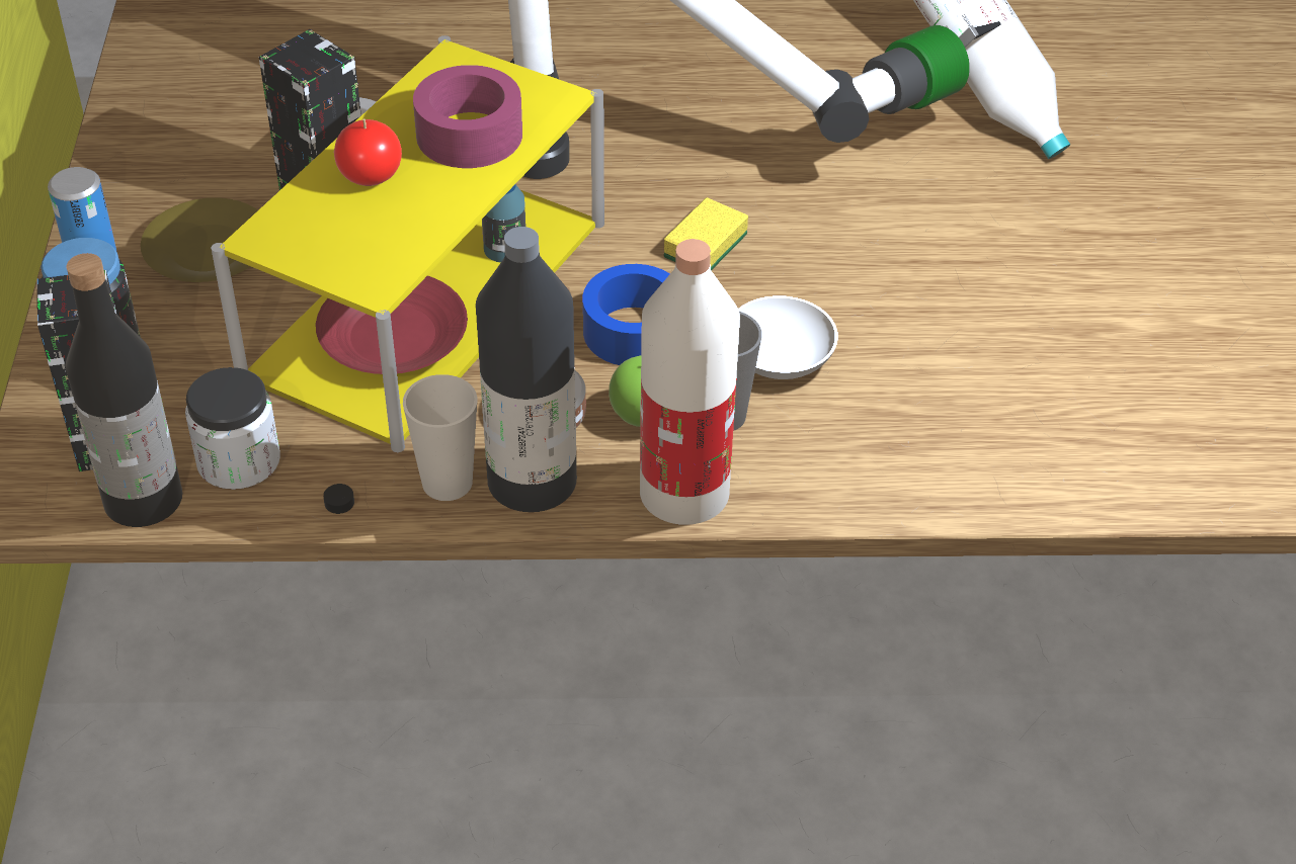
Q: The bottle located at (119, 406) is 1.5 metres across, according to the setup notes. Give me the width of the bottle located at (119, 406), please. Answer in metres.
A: 1.5 metres can't be right. It looks like about 0.07 metres.
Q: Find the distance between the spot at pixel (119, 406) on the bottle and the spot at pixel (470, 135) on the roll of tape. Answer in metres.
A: about 0.44 metres
